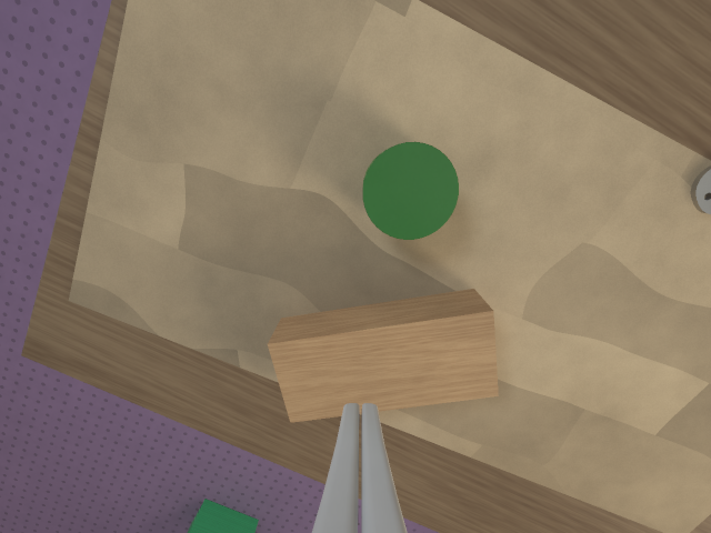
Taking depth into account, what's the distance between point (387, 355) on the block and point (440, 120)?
12.6 centimeters
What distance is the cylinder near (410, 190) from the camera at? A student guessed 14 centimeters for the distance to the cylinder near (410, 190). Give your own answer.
15.1 centimeters
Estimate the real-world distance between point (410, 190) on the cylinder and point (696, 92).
15.3 centimeters
